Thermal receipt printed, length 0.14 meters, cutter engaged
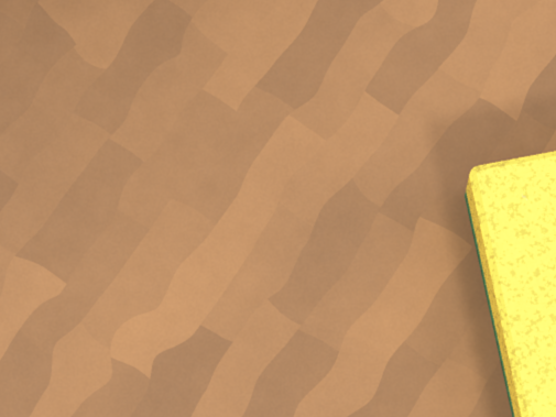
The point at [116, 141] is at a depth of 1.4 meters.
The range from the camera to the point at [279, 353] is 1.4 meters.
